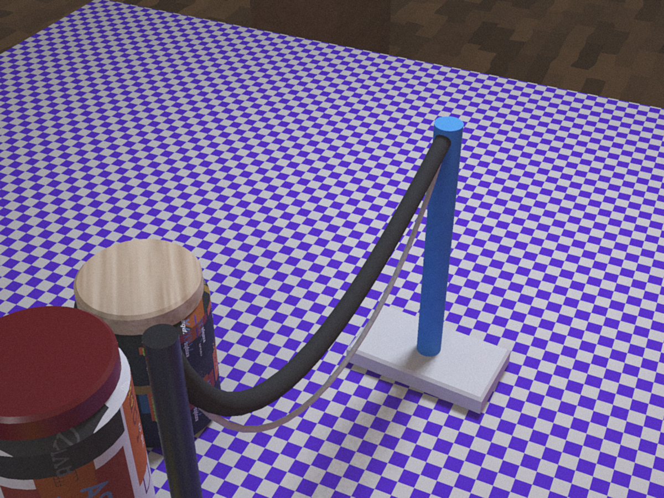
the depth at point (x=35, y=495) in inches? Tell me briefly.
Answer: Somewhere near 15.9 inches.
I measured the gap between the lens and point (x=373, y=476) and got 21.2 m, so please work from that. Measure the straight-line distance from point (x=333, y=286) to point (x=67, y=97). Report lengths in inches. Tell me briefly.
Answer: Just about 16.3 inches.
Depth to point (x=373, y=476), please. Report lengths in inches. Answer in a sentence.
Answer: It looks closer to 21.2 inches, so I'd double-check that 21.2 m.
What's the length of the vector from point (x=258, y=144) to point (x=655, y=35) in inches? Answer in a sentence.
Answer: I get 87.8 inches.
